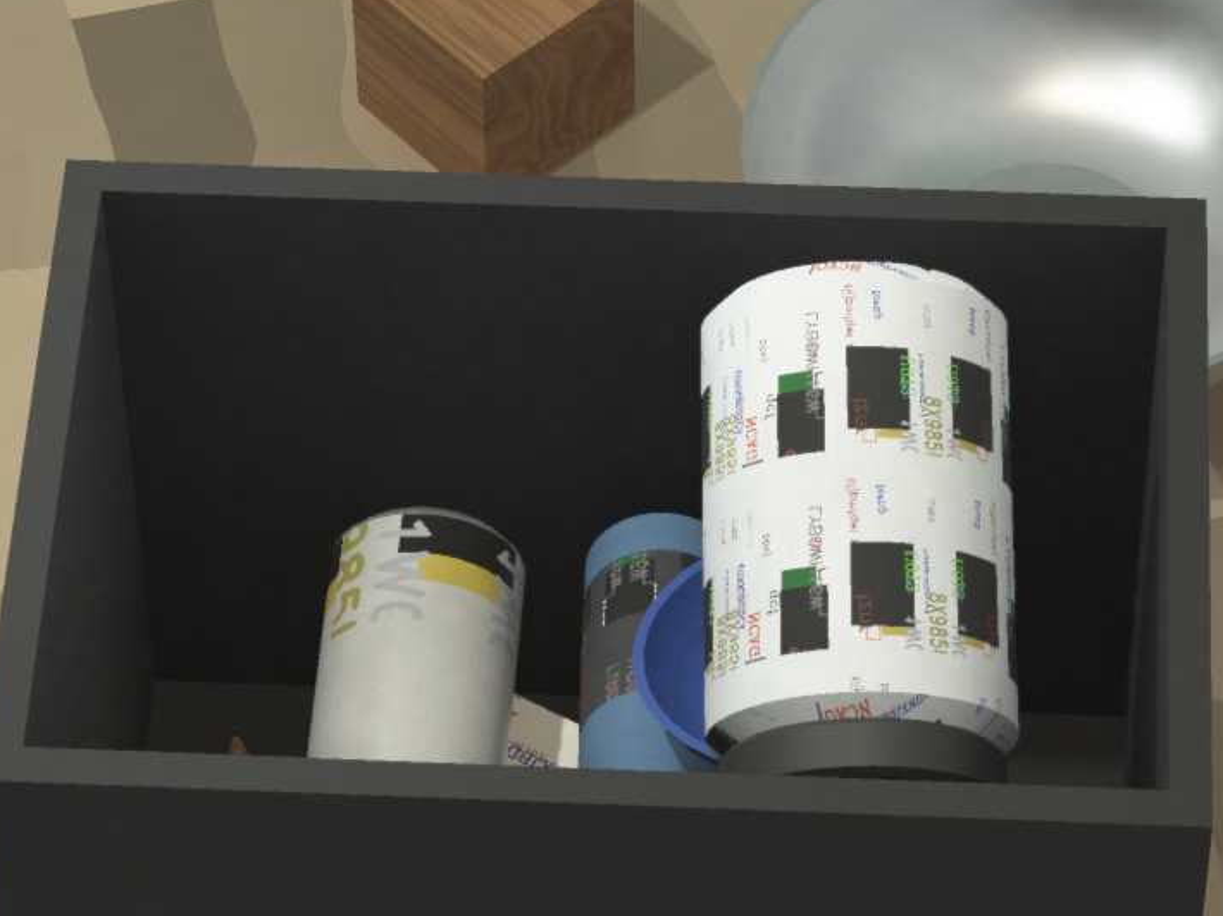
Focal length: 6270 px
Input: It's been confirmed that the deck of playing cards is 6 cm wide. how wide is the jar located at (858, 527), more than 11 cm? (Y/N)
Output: N.
